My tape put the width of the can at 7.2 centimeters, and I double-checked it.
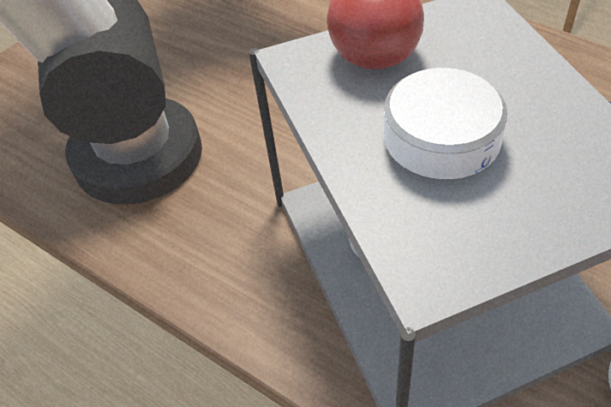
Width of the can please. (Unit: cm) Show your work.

Actual span ≈ 7.2 cm (as stated)
No estimate is needed, so the answer is 7.2 cm.
